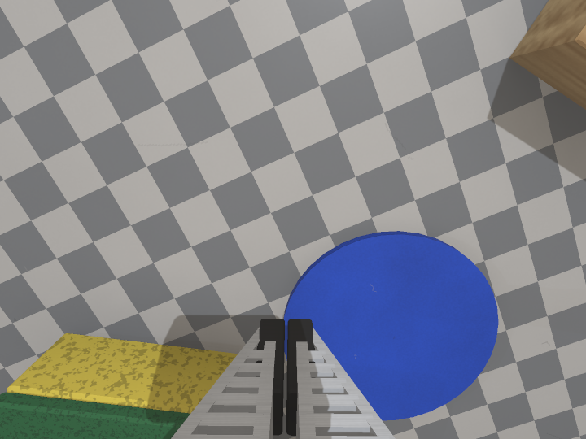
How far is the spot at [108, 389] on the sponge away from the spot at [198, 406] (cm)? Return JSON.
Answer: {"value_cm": 7}
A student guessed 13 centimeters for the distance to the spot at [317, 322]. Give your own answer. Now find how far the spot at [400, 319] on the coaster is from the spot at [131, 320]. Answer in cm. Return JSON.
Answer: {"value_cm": 11}
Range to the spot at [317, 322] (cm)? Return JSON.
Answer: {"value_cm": 14}
